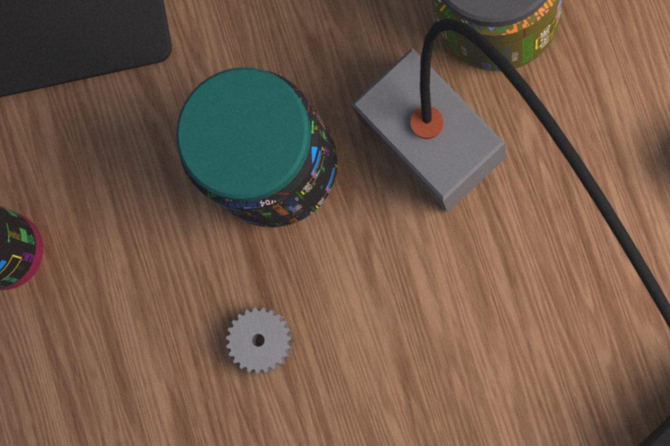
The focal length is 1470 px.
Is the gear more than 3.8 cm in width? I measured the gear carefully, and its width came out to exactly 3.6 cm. No.
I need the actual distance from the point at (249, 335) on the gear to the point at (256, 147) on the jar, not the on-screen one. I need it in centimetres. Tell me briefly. Straight line: 12.9 cm.
